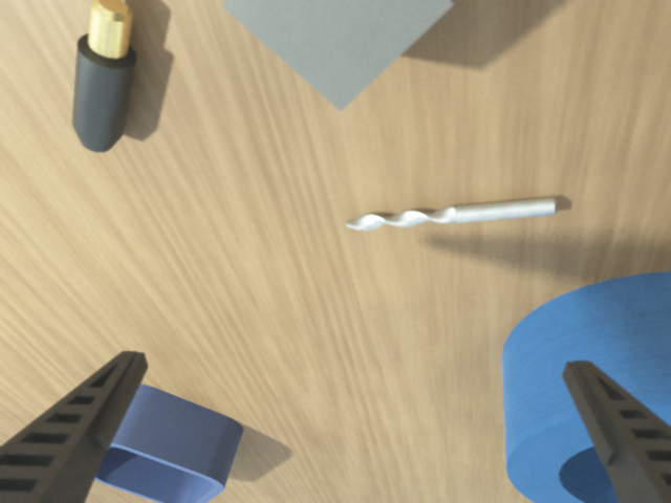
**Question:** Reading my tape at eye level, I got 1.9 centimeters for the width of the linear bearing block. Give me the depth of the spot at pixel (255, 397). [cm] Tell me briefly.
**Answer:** Roughly 29.6 centimetres.

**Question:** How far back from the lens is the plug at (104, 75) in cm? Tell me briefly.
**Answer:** Roughly 13.5 centimetres from the viewpoint.

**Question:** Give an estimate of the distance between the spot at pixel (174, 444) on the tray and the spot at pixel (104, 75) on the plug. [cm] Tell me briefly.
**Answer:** Straight line: 23.7 centimetres.

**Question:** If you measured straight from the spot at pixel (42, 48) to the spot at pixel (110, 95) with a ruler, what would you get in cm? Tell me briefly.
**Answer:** About 3.1 centimetres apart.

